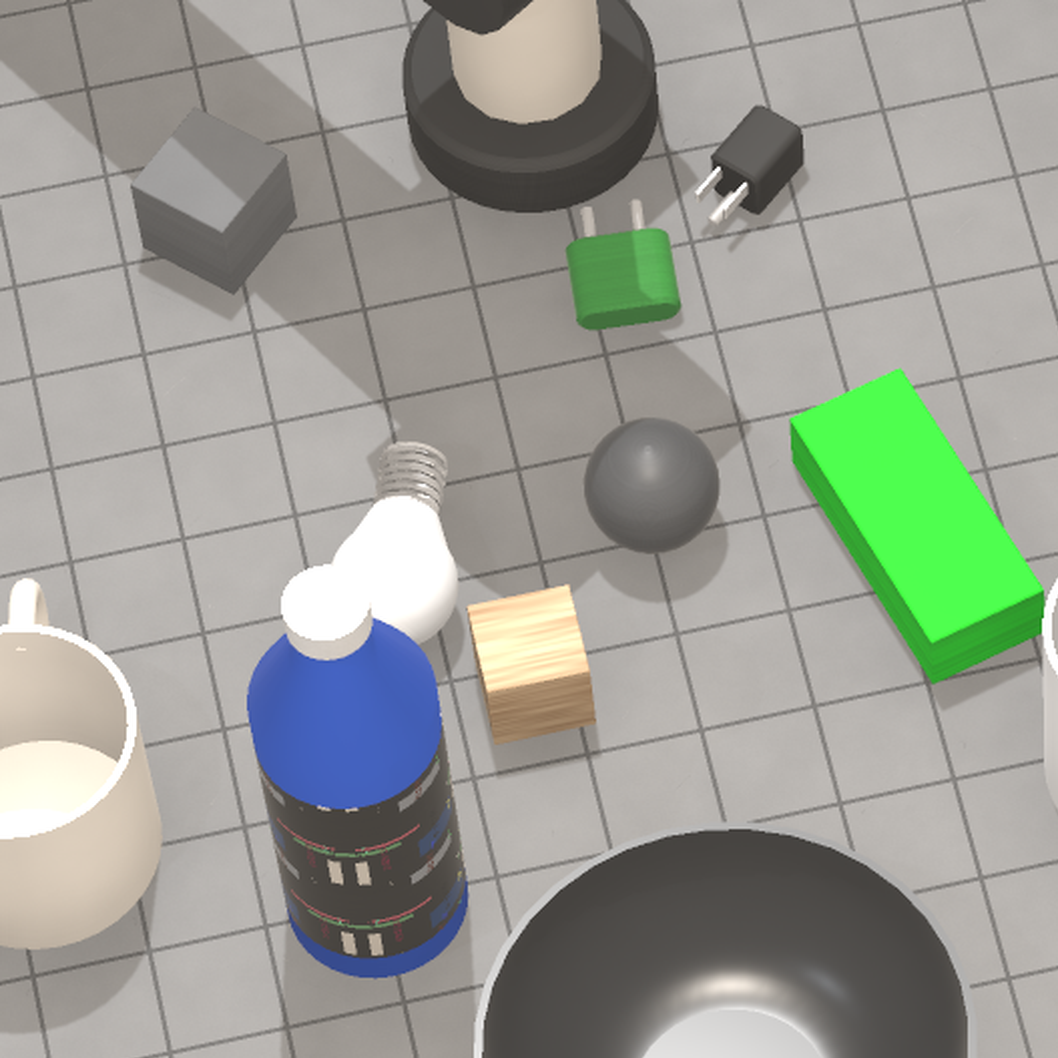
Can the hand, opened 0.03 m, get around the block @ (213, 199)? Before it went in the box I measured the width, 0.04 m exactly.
No
